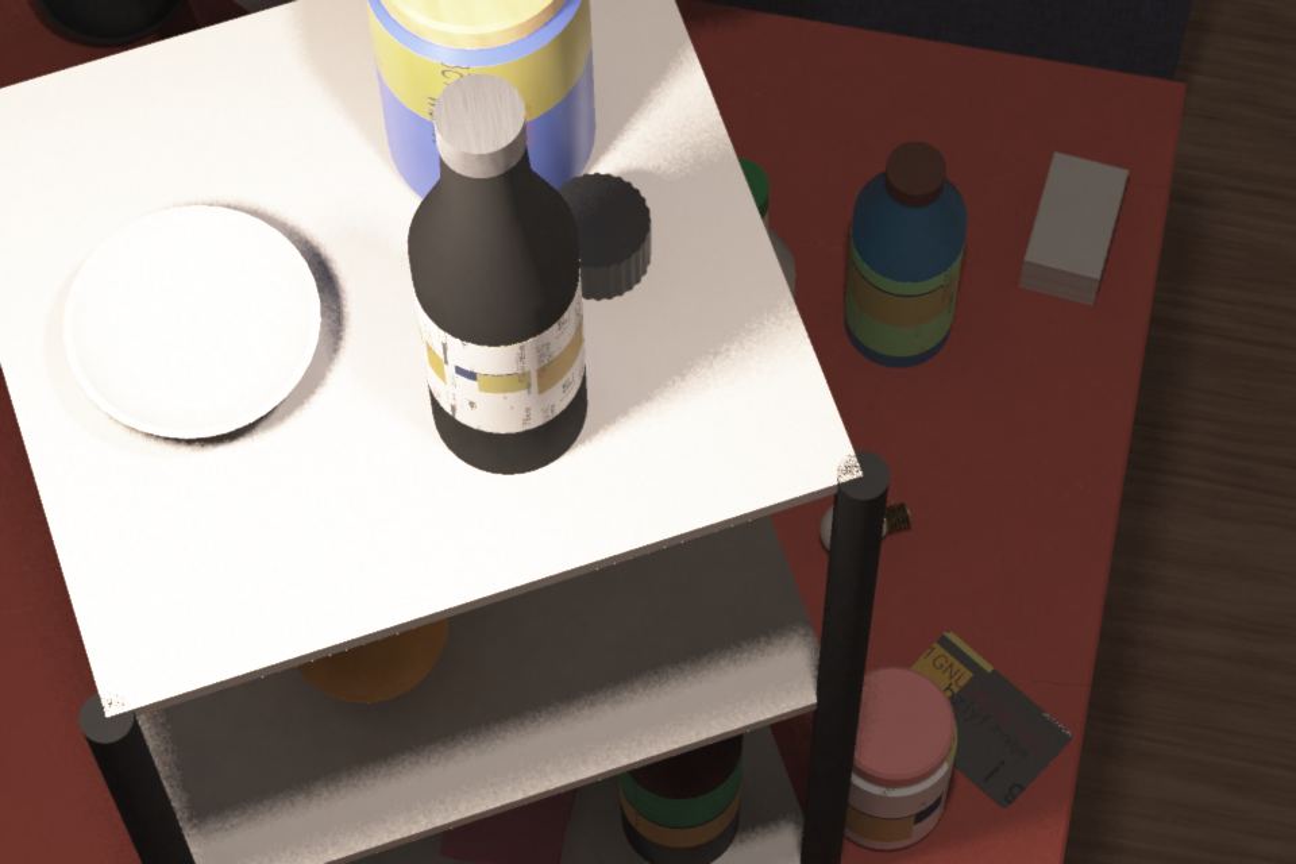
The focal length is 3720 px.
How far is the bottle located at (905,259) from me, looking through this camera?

around 1.87 meters

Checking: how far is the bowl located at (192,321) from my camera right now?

around 1.44 meters

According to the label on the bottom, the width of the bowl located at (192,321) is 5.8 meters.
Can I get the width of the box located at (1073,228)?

around 0.04 meters

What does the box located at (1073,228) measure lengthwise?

around 0.07 meters

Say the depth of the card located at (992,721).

around 1.9 meters

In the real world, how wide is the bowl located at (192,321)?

That 5.8 meters doesn't fit this picture. I'd estimate 0.1 meters.

